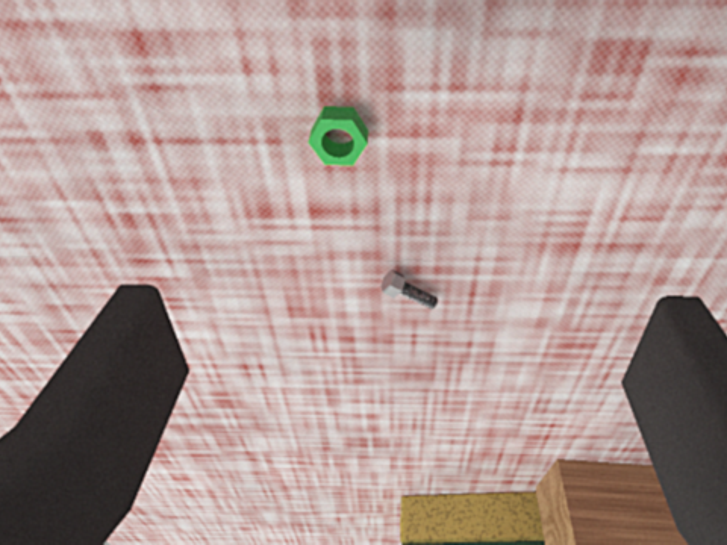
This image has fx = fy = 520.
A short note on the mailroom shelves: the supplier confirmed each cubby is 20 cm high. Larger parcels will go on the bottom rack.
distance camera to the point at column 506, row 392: 27.6 cm
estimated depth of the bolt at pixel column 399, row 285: 20.8 cm
